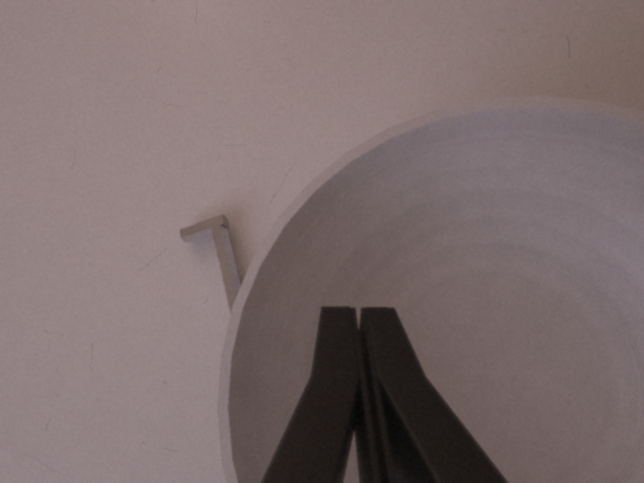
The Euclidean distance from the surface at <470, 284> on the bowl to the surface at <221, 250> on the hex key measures 3.6in.
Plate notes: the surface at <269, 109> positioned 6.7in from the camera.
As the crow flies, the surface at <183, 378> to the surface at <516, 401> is 4.6in.
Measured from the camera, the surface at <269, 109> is 6.7in away.
